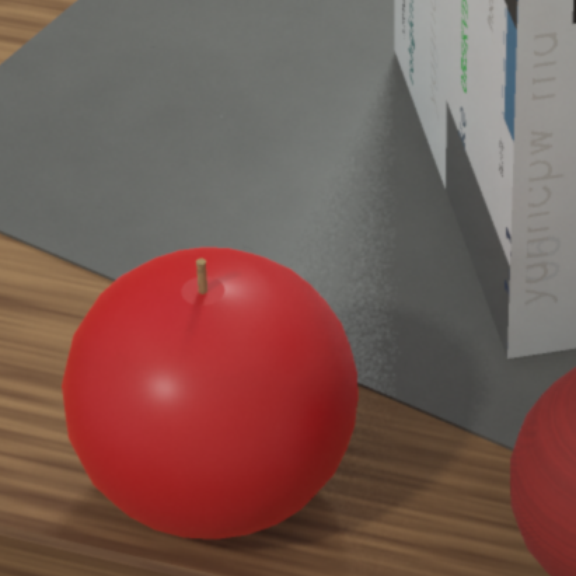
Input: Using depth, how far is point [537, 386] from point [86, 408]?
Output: 14.7 centimetres
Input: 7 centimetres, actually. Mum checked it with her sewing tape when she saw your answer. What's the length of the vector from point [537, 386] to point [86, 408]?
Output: 7 centimetres
